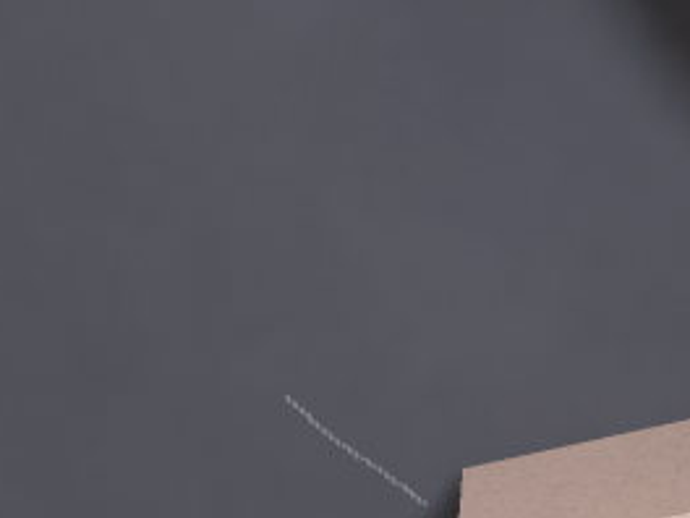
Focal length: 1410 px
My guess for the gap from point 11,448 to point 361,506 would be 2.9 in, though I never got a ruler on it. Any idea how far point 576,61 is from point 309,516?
3.8 in
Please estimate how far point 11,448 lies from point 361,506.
2.6 in
